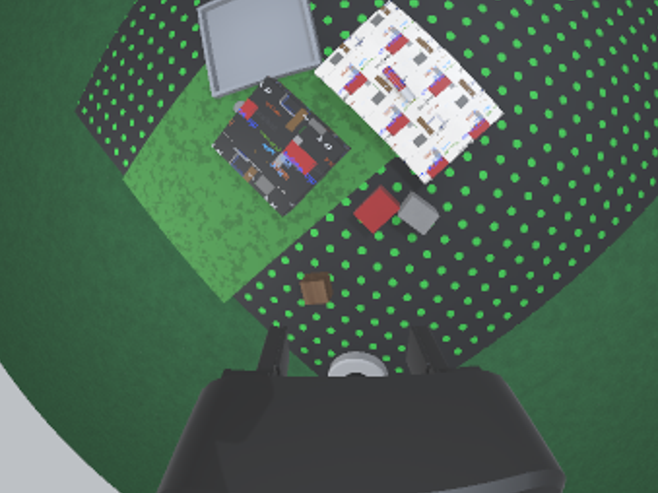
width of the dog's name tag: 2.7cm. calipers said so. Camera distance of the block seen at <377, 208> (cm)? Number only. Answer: 37.4
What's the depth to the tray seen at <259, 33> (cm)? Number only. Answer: 35.7
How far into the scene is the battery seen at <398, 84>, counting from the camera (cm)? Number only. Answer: 31.4
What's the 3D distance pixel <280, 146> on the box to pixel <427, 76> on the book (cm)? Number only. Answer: 18
